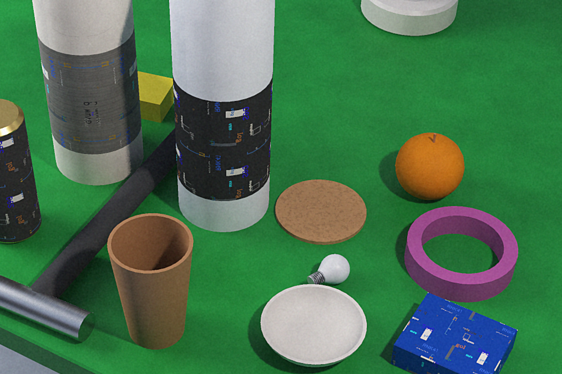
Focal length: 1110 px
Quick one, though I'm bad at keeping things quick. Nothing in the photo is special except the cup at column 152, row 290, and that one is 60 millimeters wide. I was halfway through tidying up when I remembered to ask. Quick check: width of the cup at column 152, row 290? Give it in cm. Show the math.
Actual span ≈ 6.0 cm (your figure)
So the width is 6.0 cm.
